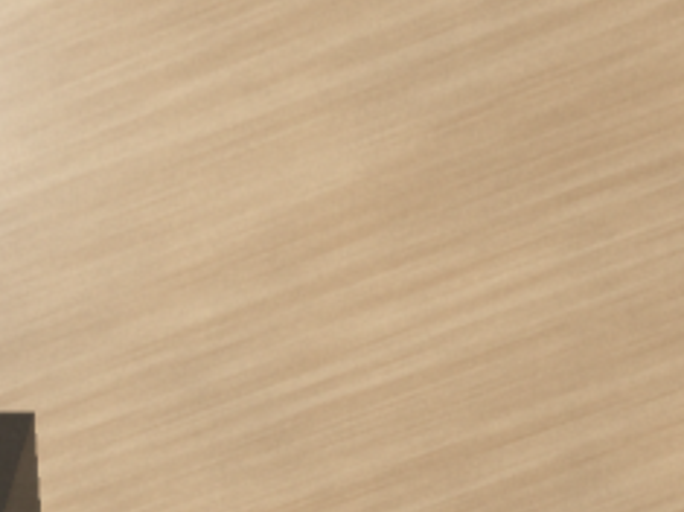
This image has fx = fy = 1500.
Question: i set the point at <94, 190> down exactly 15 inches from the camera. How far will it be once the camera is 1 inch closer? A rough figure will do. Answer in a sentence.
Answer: It works out to 14 inches.

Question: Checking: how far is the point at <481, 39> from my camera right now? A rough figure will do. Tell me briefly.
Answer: Depth: 15 inches.

